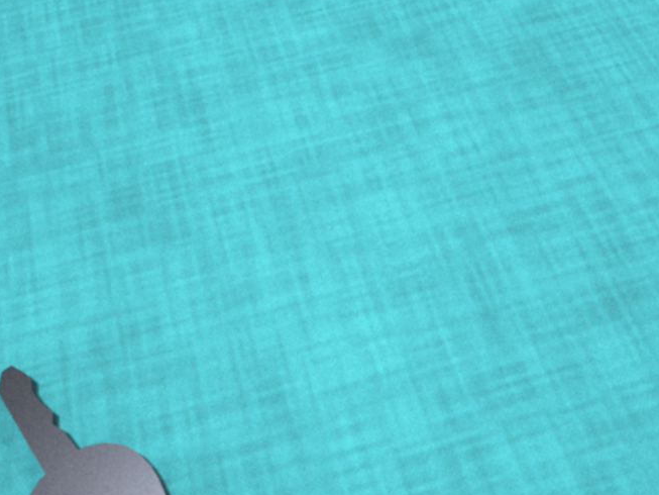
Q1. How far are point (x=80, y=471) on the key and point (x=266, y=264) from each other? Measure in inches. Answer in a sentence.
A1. The straight-line distance between point (x=80, y=471) on the key and point (x=266, y=264) is 2.2in.

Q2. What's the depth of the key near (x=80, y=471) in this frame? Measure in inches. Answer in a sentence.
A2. Relative to the camera, the key near (x=80, y=471) sits at a depth of 5.2in.

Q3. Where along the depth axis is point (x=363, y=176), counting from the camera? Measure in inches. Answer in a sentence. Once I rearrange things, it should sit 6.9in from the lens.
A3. Along the camera's viewing axis, point (x=363, y=176) is 6.5in out.

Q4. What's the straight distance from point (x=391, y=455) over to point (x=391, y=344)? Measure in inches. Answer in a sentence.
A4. The direct distance between point (x=391, y=455) and point (x=391, y=344) works out to 0.9in.

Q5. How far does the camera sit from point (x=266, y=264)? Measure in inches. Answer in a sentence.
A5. Relative to the camera, point (x=266, y=264) sits at a depth of 6.1in.

